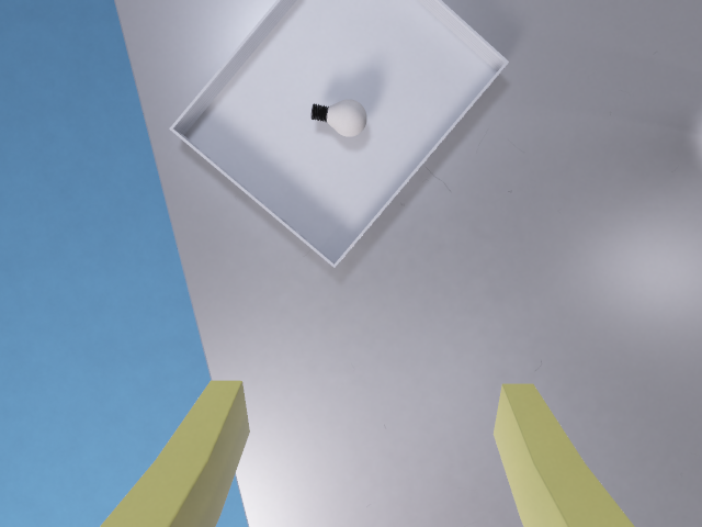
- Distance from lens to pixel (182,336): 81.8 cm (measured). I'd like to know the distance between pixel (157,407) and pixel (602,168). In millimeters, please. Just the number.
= 841
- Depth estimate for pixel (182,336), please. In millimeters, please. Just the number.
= 818
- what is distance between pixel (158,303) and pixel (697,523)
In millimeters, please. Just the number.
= 815
